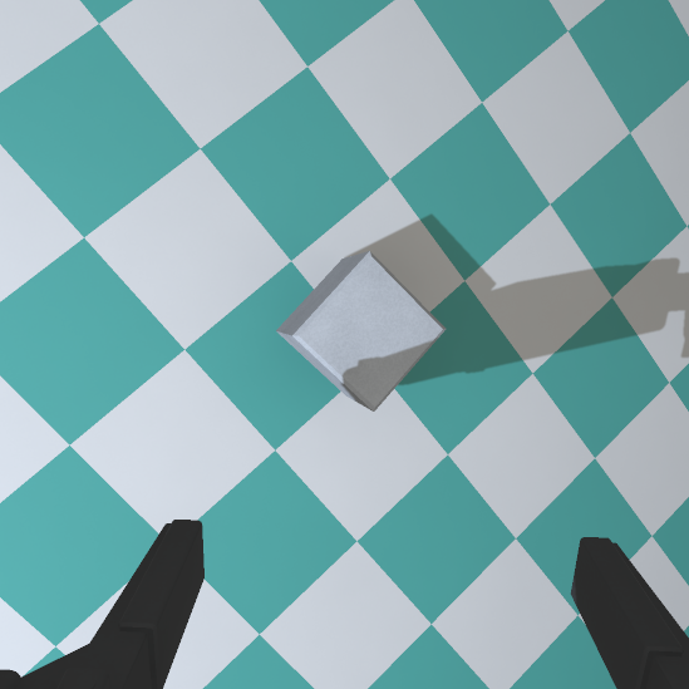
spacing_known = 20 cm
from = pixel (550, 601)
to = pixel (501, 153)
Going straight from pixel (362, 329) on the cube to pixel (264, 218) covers 6.2 cm.
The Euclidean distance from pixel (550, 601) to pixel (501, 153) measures 20 cm.
